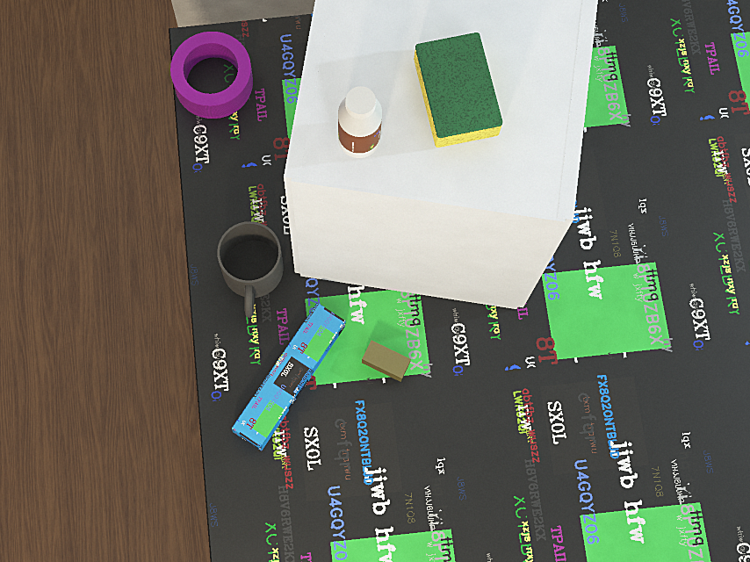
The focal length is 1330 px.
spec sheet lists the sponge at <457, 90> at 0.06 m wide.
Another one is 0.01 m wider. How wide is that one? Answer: 0.07 m
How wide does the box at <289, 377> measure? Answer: Approximately 0.04 m
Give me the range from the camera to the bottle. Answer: Approximately 1.08 m
